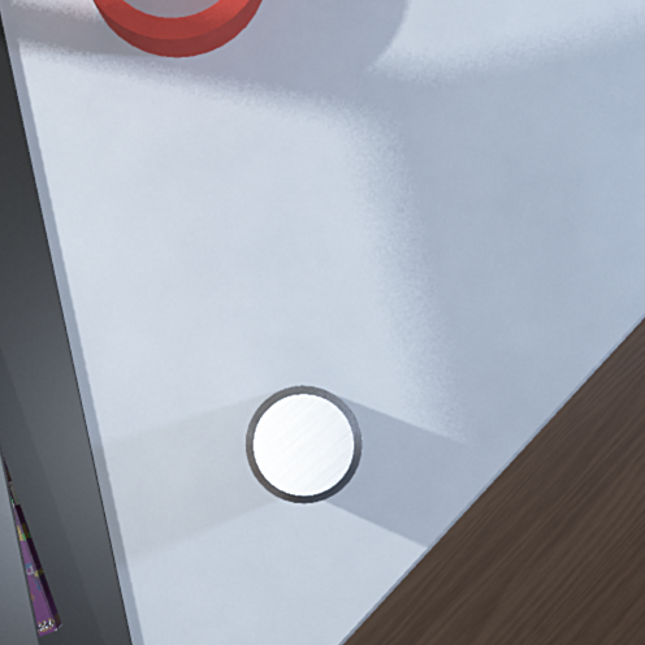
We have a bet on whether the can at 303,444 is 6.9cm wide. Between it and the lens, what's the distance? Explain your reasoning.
Real size ≈ 5.2 cm
Edges: (246, 444), (362, 444)
Size in the image = 362 − 246 = 116 px
Focal length ≈ 1650 px
Distance from the camera = focal length × real size / size in the image = 1650 × 5.2 / 116 = 74.0 cm
